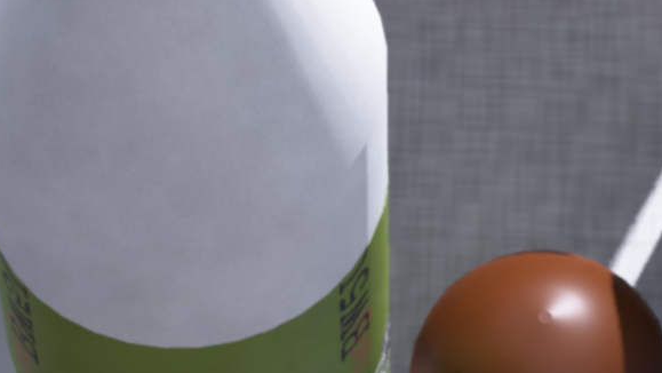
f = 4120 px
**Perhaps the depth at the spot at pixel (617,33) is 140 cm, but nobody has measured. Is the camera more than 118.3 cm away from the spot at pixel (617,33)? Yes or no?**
No

